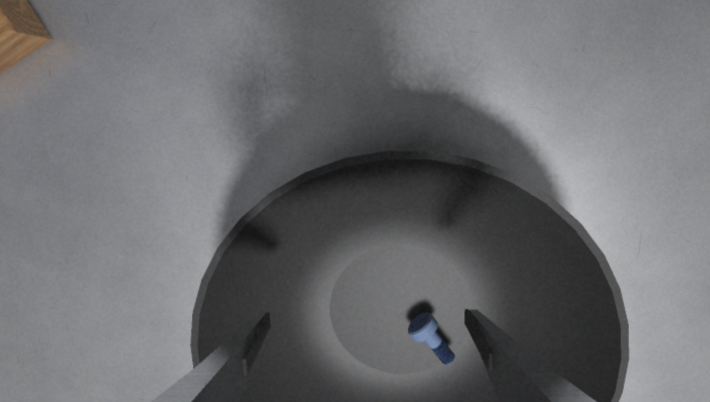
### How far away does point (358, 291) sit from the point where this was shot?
199mm

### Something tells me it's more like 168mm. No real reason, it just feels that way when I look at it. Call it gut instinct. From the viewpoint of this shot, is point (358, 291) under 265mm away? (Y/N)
Y

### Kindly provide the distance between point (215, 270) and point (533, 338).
150mm

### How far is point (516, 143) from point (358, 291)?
108mm

